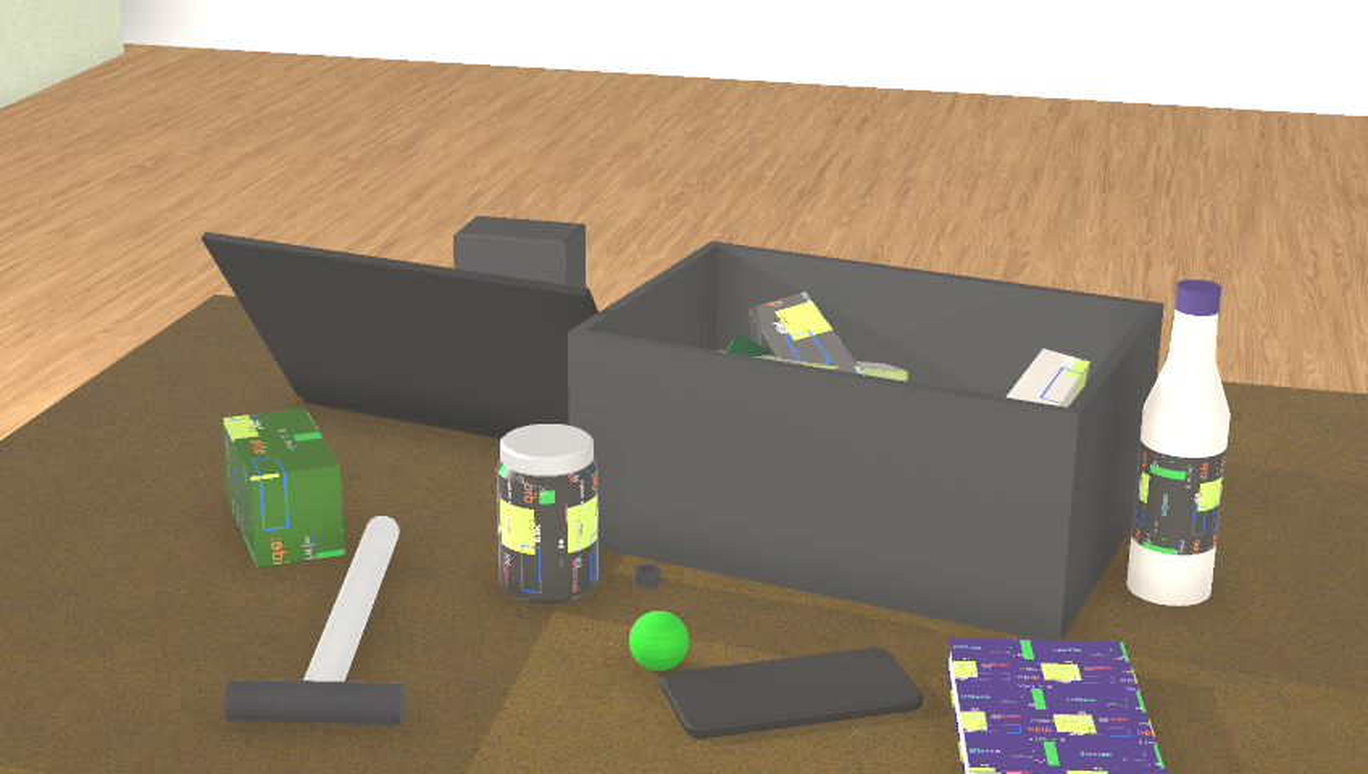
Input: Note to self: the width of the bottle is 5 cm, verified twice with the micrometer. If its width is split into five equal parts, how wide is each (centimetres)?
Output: 1 cm
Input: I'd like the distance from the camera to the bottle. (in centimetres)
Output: 123 cm
